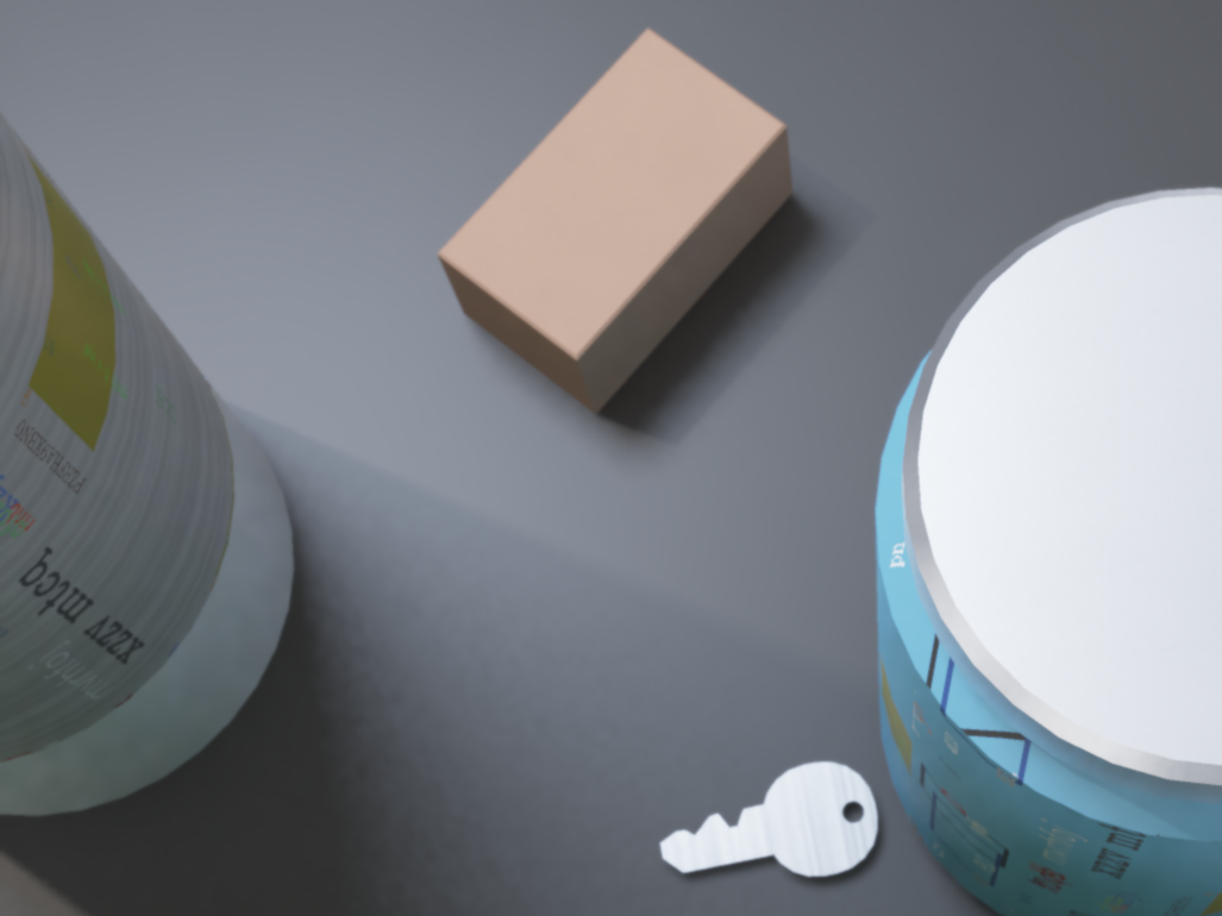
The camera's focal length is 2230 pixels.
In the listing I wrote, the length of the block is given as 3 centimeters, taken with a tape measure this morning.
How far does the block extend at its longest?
It's 3 centimeters long.
